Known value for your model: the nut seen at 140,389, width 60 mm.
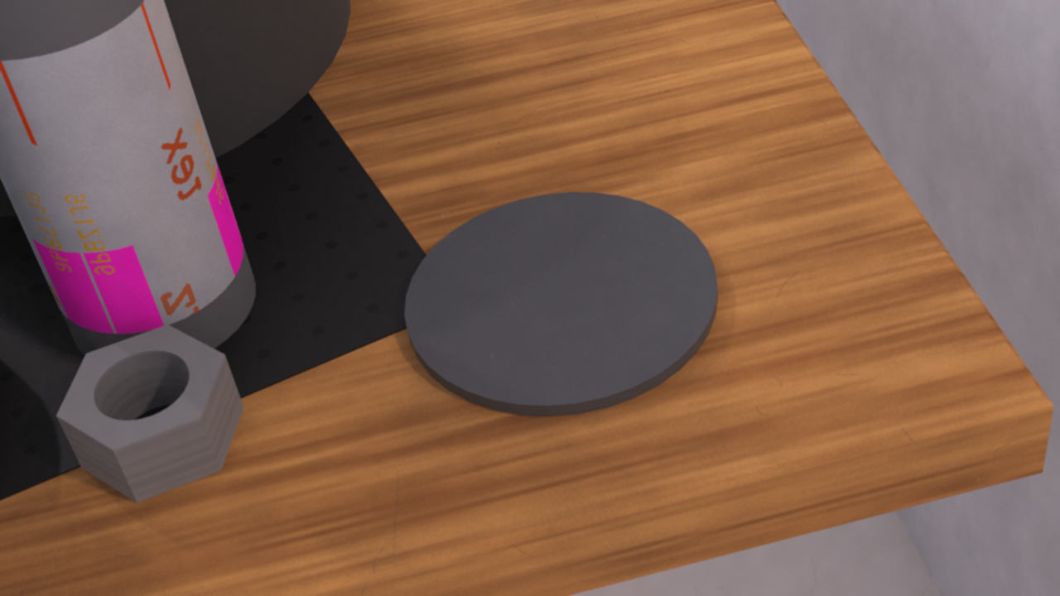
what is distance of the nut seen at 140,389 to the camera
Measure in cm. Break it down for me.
True size ≈ 6.0 cm (as stated)
Edge pixels: (70, 443), (234, 382)
Size in pixels = √((234 − 70)² + (443 − 382)²) = 175 px
Focal length ≈ 1510 px
Depth = focal length × true size / size in pixels = 1510 × 6.0 / 175 = 51.8 cm
